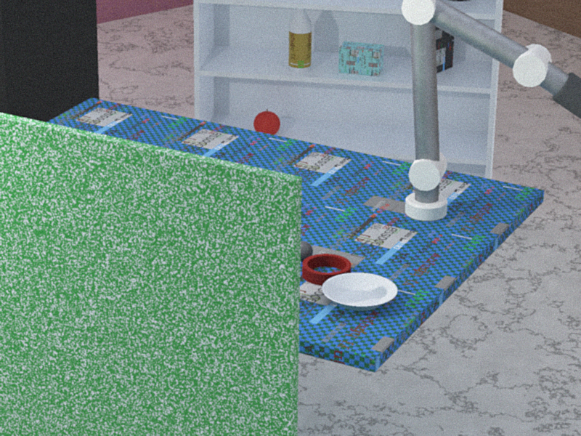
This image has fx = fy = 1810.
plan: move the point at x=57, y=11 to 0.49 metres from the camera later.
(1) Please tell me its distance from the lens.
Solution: Approximately 4.64 metres
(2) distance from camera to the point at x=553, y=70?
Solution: Approximately 3.54 metres
